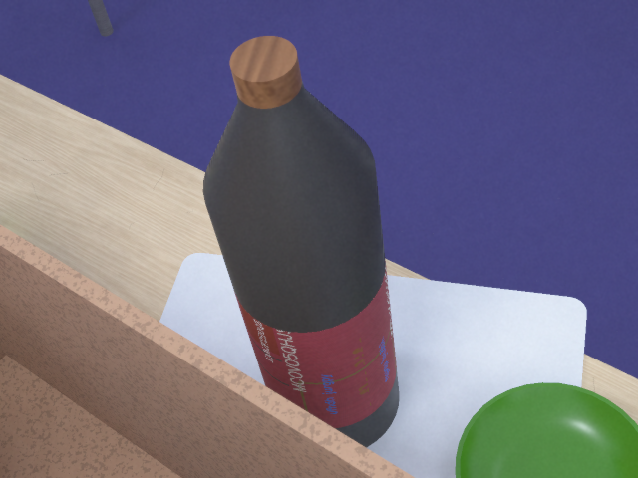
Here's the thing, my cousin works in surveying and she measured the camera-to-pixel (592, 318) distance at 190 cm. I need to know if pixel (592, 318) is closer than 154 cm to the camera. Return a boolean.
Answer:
False
